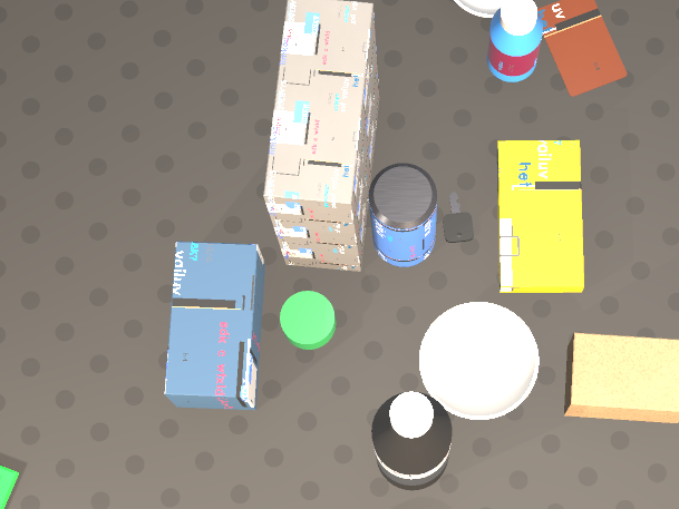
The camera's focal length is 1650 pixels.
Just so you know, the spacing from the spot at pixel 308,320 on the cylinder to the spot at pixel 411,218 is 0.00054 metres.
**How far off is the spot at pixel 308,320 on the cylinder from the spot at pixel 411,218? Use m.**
That 0.00054 metres doesn't fit this picture. I'd estimate 0.15 metres.

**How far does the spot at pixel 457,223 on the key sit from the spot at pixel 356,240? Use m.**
0.14 metres

